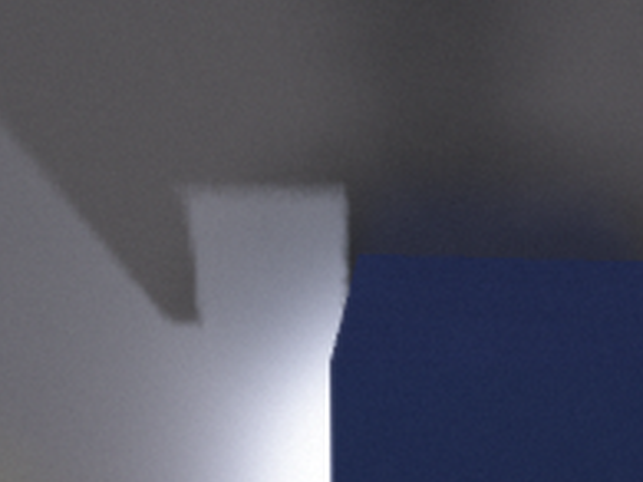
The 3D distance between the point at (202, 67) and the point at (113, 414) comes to 6 centimetres.
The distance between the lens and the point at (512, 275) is 16 centimetres.
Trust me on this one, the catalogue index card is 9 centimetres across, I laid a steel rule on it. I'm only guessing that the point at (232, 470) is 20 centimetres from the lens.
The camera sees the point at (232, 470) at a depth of 19 centimetres.
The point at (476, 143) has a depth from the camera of 17 centimetres.
